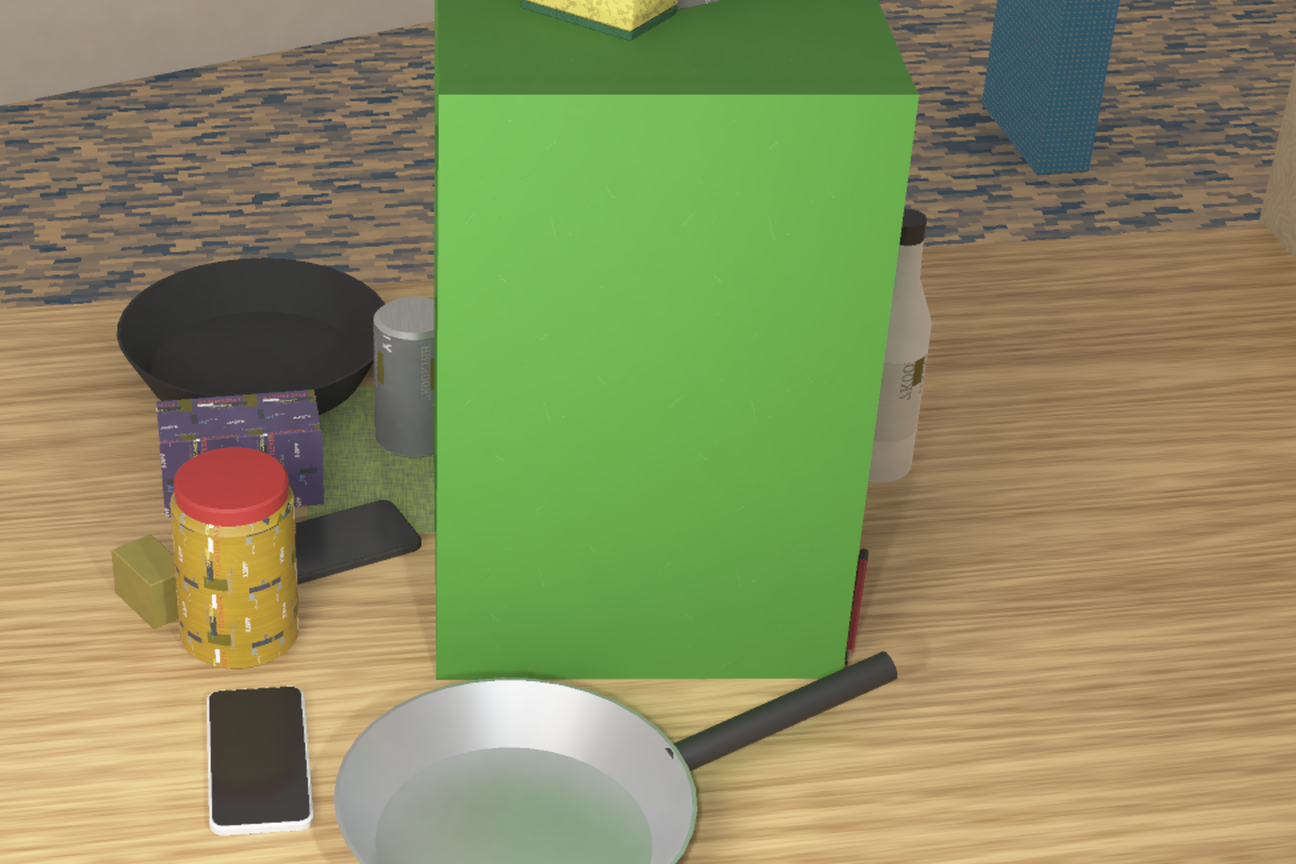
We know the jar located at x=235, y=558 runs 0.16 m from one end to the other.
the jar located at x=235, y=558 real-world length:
0.16 m
